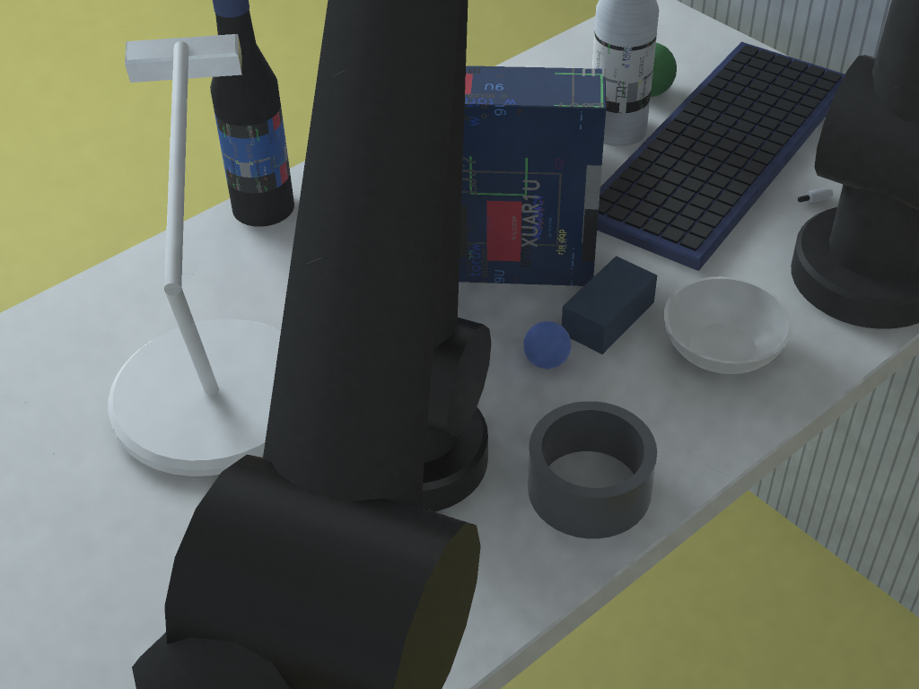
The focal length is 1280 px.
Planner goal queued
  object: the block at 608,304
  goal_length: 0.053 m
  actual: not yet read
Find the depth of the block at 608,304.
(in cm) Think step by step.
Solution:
Physical size ≈ 9.0 cm
Edges: (573, 339), (643, 269)
Size in pixels = √((643 − 573)² + (339 − 269)²) = 99 px
Distance from the camera = focal length × physical size / size in pixels = 1280 × 9.0 / 99 = 116.4 cm
